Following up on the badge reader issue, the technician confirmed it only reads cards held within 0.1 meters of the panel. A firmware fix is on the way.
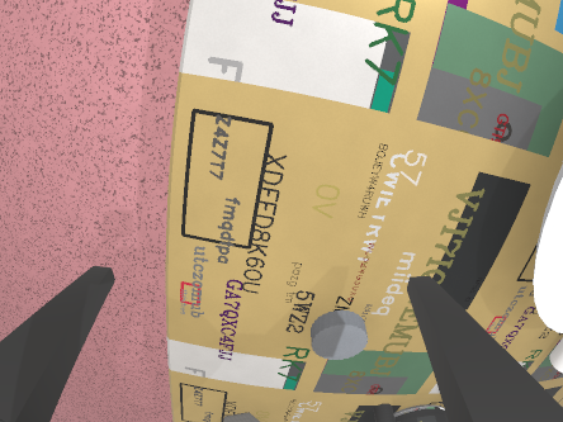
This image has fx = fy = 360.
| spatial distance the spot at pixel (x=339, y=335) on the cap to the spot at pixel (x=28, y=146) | 1.21 meters |
